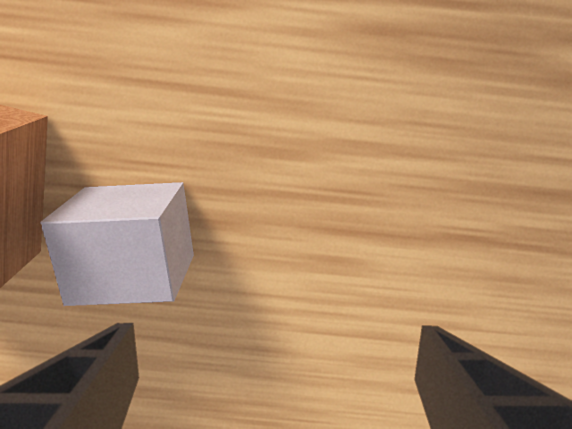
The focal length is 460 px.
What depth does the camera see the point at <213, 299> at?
The z-distance from the camera to the point at <213, 299> is 213 millimeters.
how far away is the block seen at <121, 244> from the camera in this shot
Relative to the camera, the block seen at <121, 244> sits at a depth of 160 millimeters.
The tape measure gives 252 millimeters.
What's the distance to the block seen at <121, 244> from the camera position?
Relative to the camera, the block seen at <121, 244> sits at a depth of 252 millimeters.
